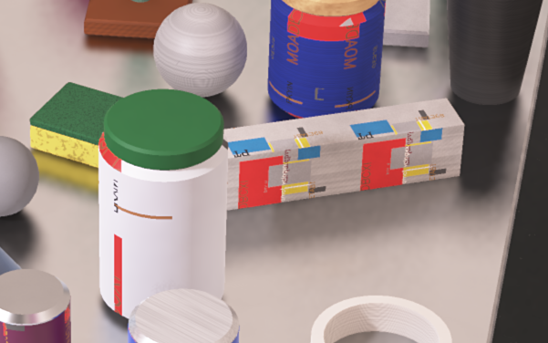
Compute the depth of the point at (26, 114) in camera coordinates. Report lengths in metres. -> 1.85 meters
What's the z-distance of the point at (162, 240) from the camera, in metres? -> 1.59 meters
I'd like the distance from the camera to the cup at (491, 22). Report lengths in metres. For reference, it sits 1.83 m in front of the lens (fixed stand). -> 1.83 meters
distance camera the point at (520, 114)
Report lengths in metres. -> 1.87 meters
